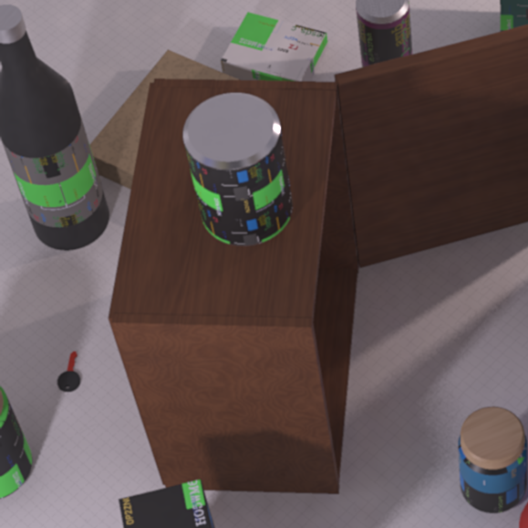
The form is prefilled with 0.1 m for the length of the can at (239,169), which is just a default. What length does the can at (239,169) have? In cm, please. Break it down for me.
Depth ≈ 147.2 cm
Endpoints: (225, 93), (250, 245)
Apparent size = √((250 − 225)² + (245 − 93)²) = 154 px
Focal length ≈ 1880 px
Physical size = depth × apparent size ÷ focal length = 147.2 × 154 ÷ 1880 = 12.1 cm
